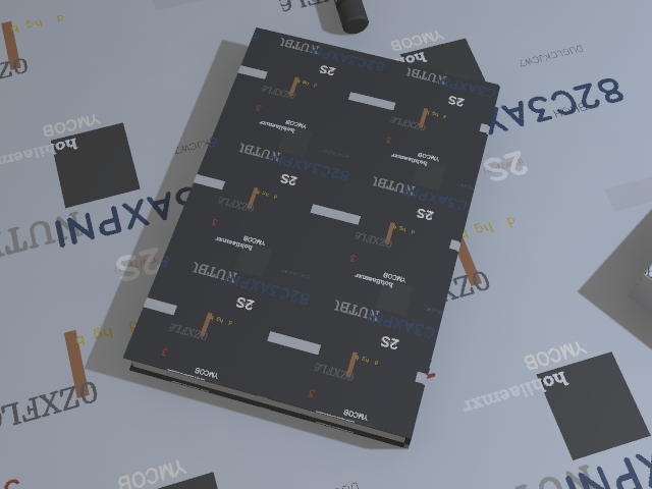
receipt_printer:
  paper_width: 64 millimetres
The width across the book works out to 132 millimetres.
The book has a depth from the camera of 466 millimetres.
